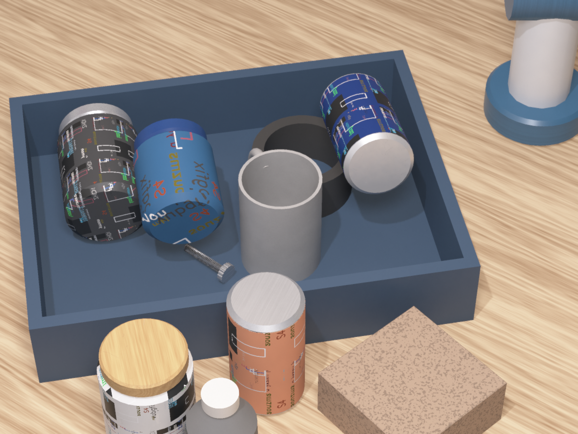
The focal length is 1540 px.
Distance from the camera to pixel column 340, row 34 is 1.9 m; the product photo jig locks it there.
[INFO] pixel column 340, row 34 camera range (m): 1.9
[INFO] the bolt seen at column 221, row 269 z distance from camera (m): 1.6
